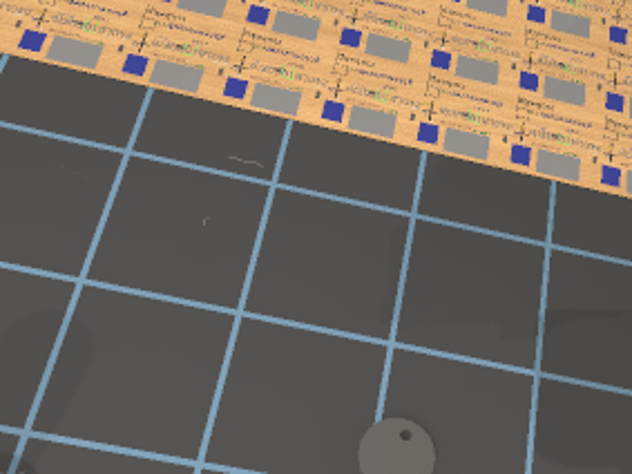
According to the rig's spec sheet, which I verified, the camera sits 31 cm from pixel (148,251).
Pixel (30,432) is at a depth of 27.1 cm.
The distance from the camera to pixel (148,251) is 31 cm.
